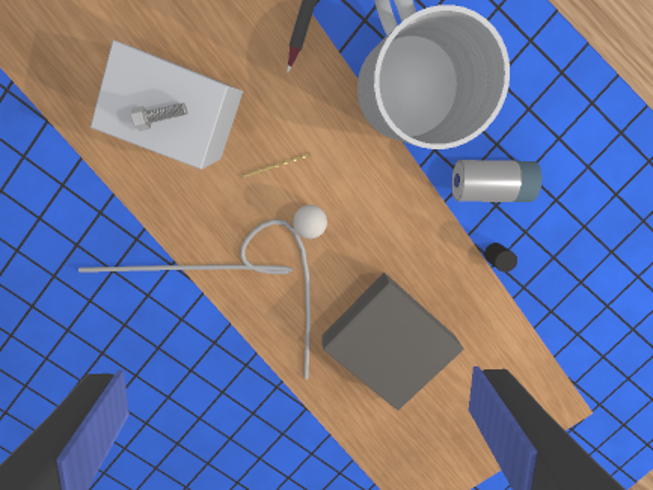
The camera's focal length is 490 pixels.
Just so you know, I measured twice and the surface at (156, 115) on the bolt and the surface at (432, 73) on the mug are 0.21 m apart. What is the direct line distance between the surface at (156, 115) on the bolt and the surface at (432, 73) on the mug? 0.21 m.
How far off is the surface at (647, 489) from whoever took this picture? About 1.348 m.
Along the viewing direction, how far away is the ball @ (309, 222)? About 0.387 m.
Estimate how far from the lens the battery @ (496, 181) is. About 0.381 m.
